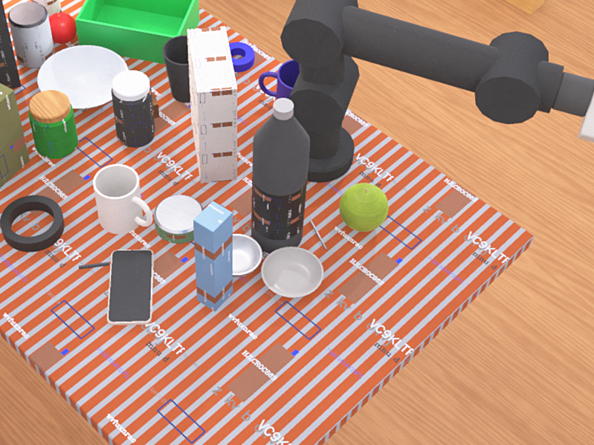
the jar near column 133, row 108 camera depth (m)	1.82
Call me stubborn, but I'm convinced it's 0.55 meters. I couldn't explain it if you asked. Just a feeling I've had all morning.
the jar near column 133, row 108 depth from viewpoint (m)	1.82
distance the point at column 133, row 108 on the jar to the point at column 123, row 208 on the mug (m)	0.2
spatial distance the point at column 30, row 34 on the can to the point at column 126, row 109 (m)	0.28
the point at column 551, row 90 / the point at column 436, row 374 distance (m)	1.2
